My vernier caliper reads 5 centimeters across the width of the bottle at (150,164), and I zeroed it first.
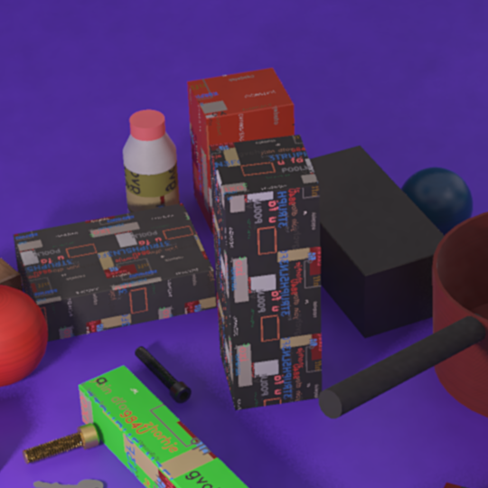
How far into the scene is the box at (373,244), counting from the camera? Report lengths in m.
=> 1.78
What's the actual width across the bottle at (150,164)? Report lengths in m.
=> 0.05
